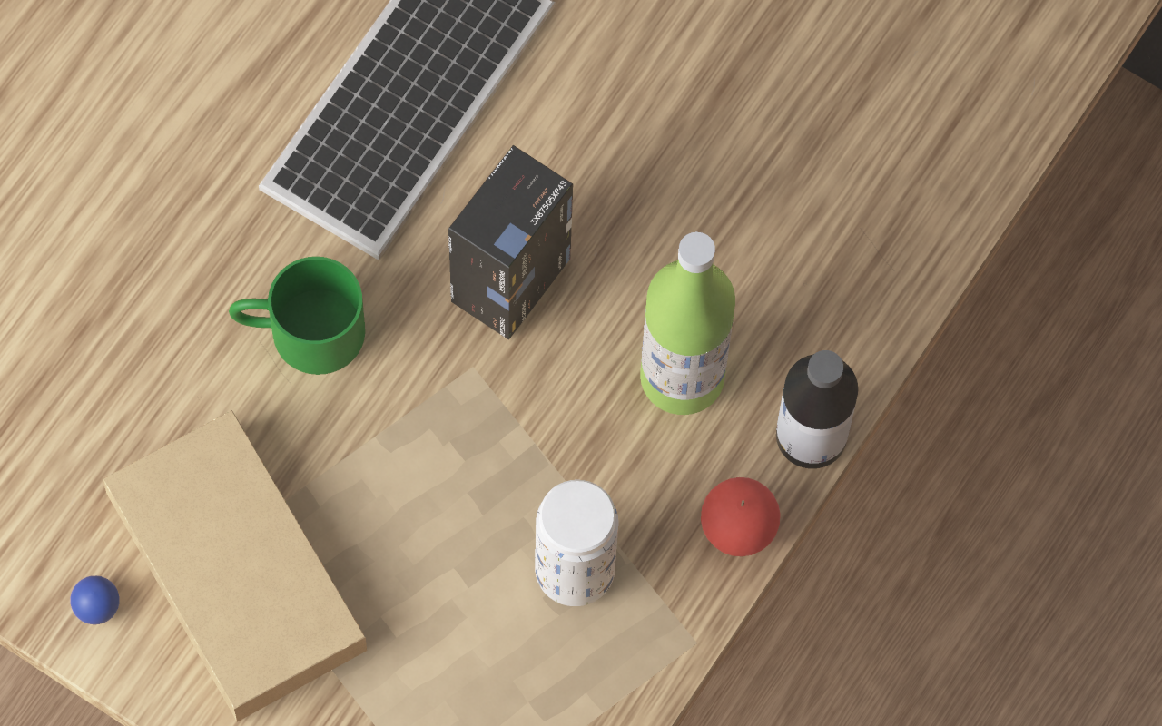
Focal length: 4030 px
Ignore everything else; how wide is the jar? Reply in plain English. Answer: My estimate is 0.07 m.
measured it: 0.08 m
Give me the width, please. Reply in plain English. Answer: It's 0.08 m, as stated.
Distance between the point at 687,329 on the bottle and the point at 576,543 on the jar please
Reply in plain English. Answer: 0.24 m
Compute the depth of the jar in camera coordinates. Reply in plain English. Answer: The depth is 3.96 m.
